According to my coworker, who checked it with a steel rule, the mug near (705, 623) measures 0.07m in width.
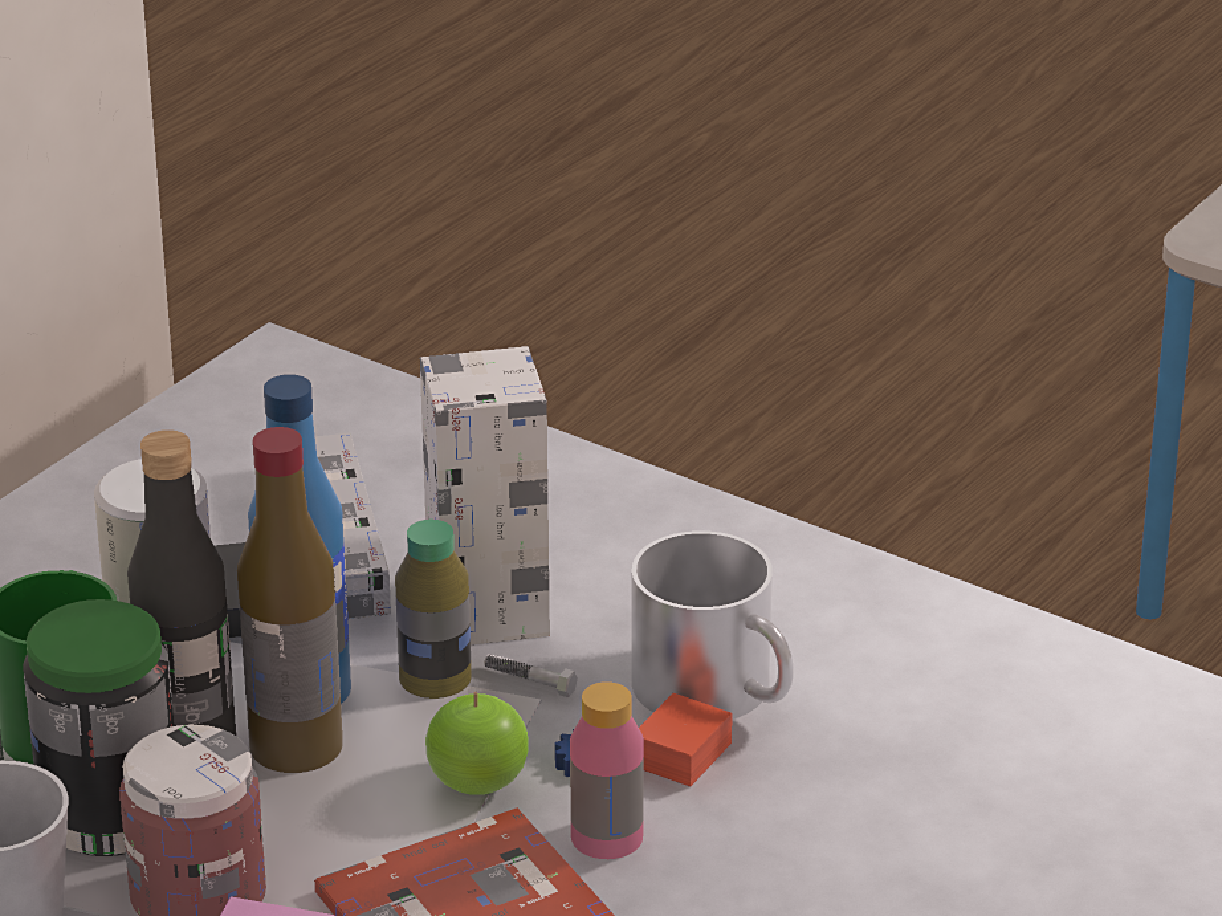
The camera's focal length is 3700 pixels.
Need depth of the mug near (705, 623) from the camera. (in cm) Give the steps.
Actual size ≈ 7.0 cm (from the question)
Endpoints: (633, 623), (775, 625)
Size in the image = √((775 - 633)² + (625 - 623)²) = 142 px
Depth = focal length · actual size / size in the image = 3700 · 7.0 / 142 = 182.4 cm
